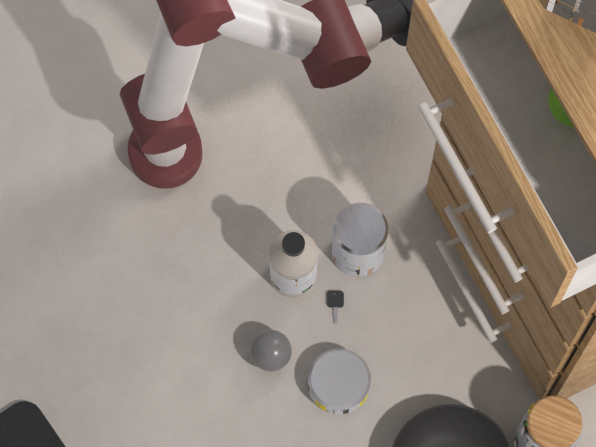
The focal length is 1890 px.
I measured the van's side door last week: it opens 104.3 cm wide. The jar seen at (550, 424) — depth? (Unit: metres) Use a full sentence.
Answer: The distance from the camera to the jar seen at (550, 424) is 2.42 metres.
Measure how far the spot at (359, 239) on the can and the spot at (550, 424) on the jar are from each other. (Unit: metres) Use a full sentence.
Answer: The vector from the spot at (359, 239) on the can to the spot at (550, 424) on the jar has a length of 0.35 metres.
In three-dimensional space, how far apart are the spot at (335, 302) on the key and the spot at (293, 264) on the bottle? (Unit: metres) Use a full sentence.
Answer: In the real scene, the spot at (335, 302) on the key and the spot at (293, 264) on the bottle are separated by 0.13 metres, point to point.
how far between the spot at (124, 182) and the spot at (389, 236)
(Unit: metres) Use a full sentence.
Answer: The vector from the spot at (124, 182) to the spot at (389, 236) has a length of 0.38 metres.
